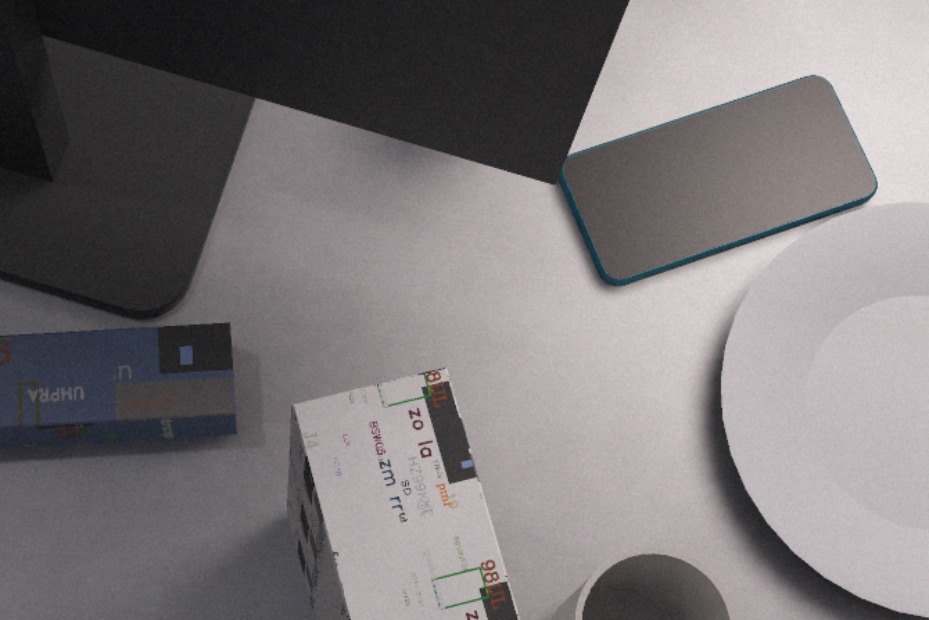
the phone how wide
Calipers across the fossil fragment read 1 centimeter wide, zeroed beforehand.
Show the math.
Distance from the camera ≈ 90.8 cm
Opposite edges: (694, 113), (740, 245)
Size in the image = sqrt((740 - 694)^2 + (245 - 113)^2) = 140 px
Focal length ≈ 1780 px
Physical size = distance from the camera * size in the image / focal length = 90.8 * 140 / 1780 = 7.1 cm
